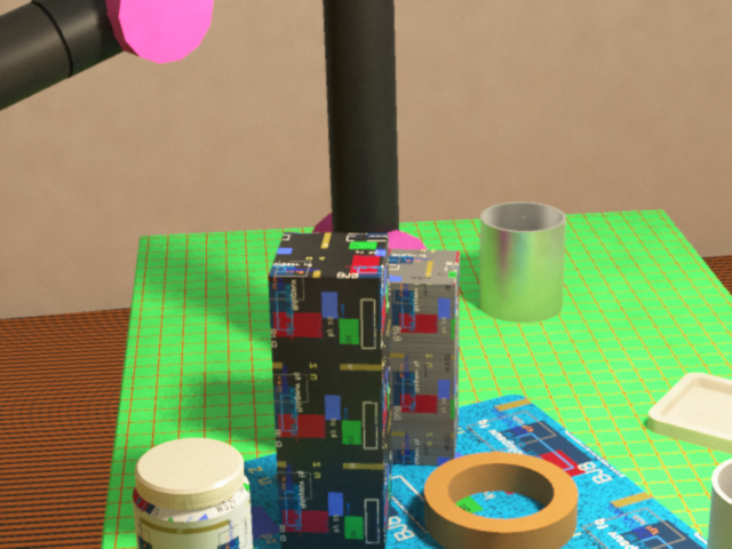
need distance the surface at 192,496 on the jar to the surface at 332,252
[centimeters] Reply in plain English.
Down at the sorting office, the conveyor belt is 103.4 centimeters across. The direct distance between the surface at 192,496 on the jar and the surface at 332,252 works out to 19 centimeters.
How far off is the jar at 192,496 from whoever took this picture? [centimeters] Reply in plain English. The camera is separated from the jar at 192,496 by 91.7 centimeters.
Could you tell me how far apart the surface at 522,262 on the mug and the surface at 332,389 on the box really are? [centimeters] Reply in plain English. A string stretched from the surface at 522,262 on the mug to the surface at 332,389 on the box would measure 41.6 centimeters.
